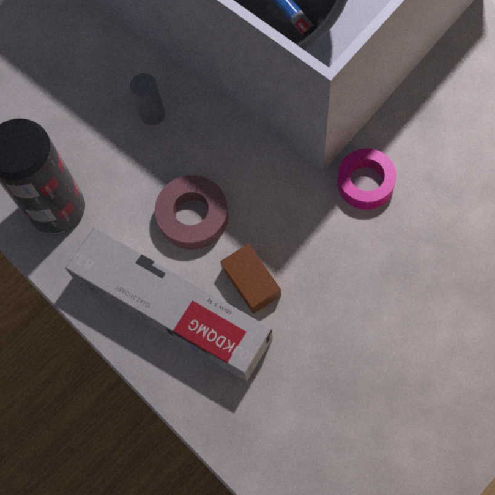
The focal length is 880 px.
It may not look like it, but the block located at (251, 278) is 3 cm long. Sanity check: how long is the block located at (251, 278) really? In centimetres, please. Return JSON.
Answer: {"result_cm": 3}
